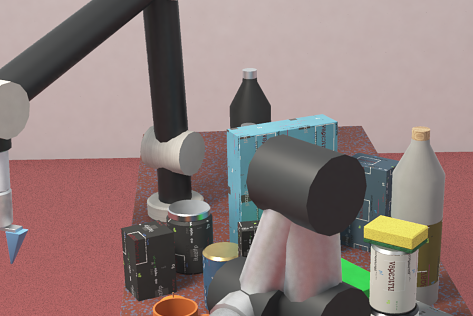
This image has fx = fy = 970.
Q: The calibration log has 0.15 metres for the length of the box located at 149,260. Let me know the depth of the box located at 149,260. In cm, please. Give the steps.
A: Actual size ≈ 15.0 cm (given)
Endpoints: (146, 222), (152, 298)
Size in pixels = √((152 − 146)² + (298 − 222)²) = 76 px
Depth = focal length × actual size / size in pixels = 970 × 15.0 / 76 = 191.4 cm
